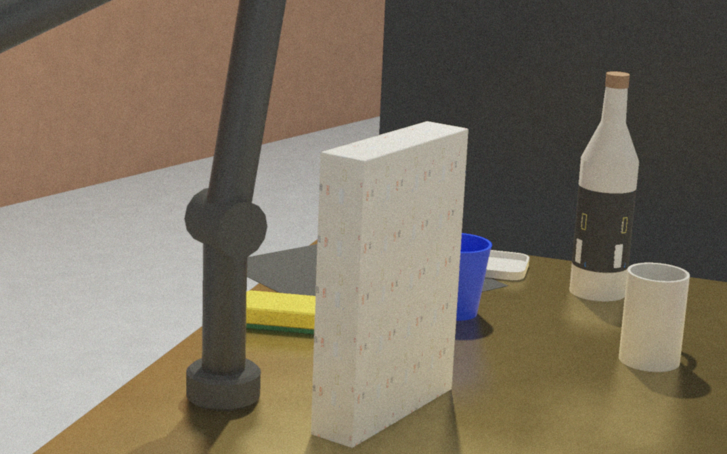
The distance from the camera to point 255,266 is 1.97 m.
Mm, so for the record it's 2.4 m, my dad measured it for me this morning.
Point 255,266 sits 2.4 m from the camera.
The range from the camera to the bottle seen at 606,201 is 2.26 m.
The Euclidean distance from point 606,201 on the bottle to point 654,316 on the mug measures 0.31 m.
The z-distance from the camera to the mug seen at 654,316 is 2 m.
